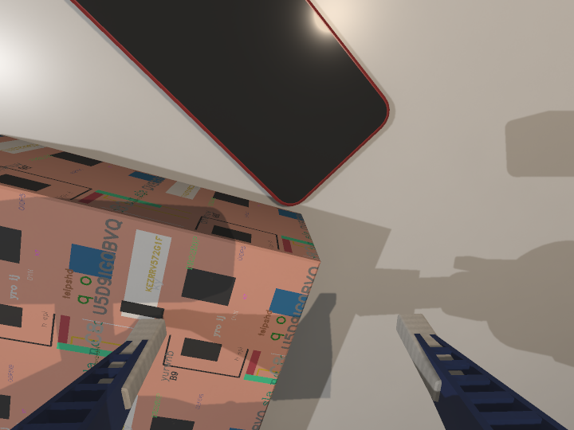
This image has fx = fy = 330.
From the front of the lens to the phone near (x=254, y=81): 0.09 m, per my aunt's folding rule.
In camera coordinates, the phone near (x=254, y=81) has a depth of 0.09 m.
